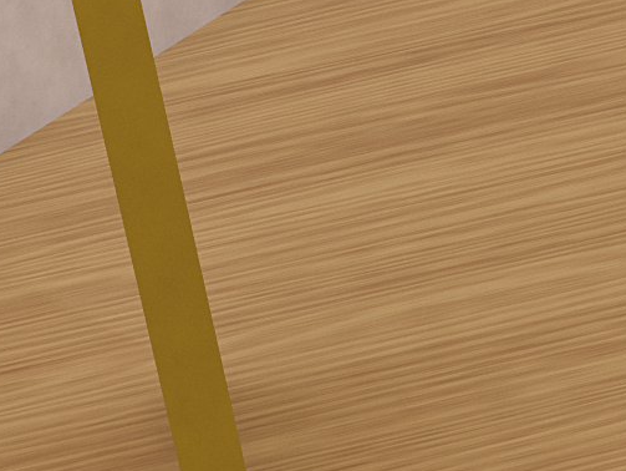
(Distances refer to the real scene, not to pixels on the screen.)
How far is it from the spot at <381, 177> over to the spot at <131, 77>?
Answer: Estimated: 1.06 metres.
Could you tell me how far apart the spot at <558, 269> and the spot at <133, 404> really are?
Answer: I get 0.4 metres.
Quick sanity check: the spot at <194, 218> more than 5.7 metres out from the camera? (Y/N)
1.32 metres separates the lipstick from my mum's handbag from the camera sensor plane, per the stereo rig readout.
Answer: N.
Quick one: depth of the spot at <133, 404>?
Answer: 3.46 metres, roughly.
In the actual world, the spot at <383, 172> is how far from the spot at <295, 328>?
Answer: That's roughly 0.36 metres.
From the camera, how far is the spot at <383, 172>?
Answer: Estimated at 3.87 metres.
